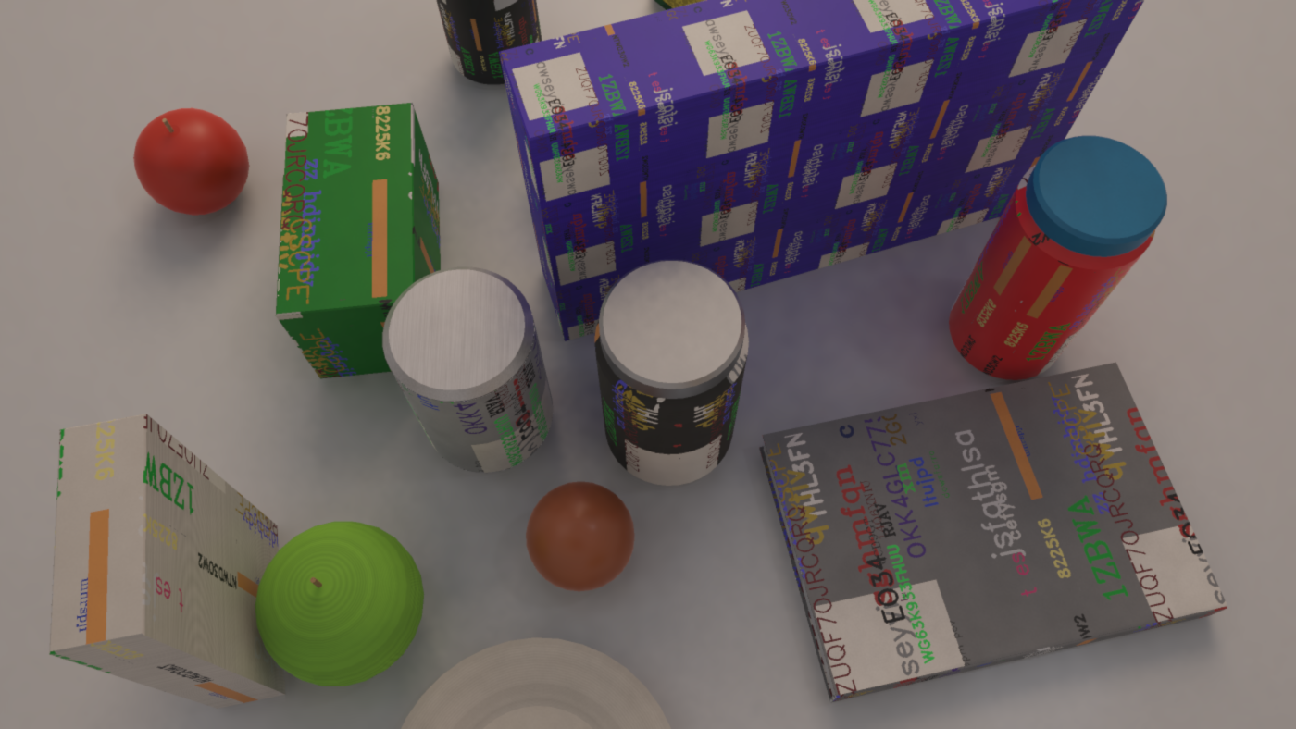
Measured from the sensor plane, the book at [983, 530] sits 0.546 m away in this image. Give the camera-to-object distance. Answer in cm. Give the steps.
Distance from the camera ~ 54.6 cm (as stated)
Answer: 54.6 cm
